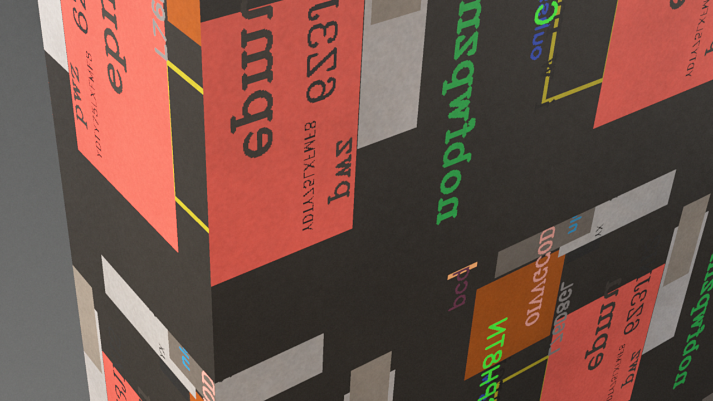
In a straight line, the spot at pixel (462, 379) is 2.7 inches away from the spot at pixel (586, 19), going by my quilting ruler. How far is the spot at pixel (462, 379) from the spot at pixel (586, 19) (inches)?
2.7 inches

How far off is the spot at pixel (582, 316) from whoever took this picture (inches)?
8.5 inches

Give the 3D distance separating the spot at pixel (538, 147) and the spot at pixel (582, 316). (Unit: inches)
2 inches

